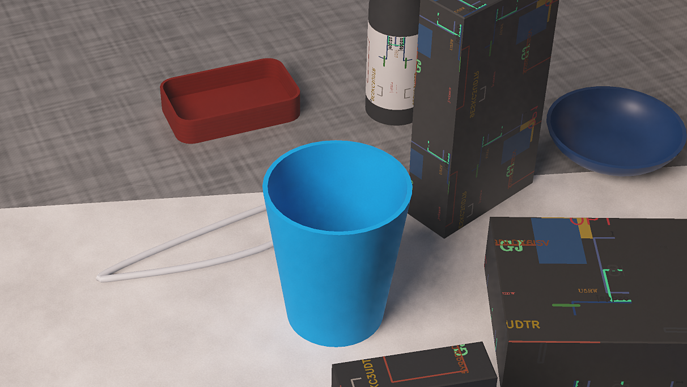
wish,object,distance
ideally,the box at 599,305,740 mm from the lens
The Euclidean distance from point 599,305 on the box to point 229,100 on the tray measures 364 mm.
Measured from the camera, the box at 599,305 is 752 mm away.
